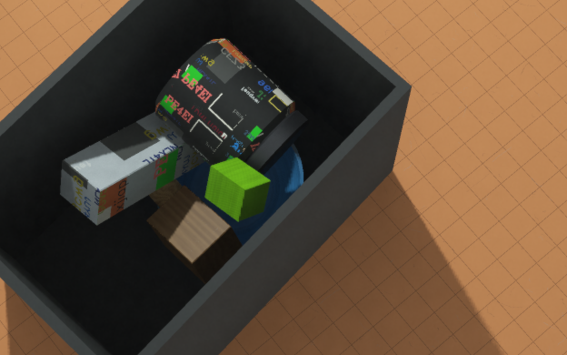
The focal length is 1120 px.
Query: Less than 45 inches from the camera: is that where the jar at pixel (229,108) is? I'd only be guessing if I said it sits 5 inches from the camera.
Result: Yep.
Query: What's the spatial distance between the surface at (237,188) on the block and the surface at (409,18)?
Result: I'd say 12.9 inches.
